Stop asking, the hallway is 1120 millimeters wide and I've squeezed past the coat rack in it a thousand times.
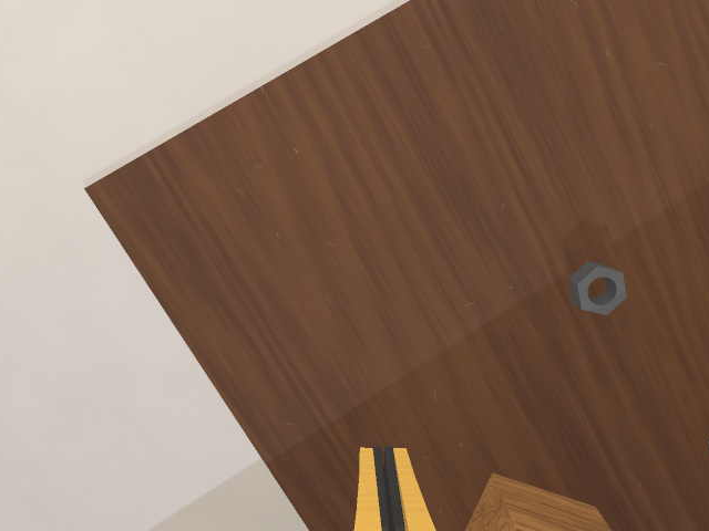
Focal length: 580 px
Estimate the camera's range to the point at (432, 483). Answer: Maybe 269 millimeters.
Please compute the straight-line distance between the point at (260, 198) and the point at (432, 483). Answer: About 153 millimeters.
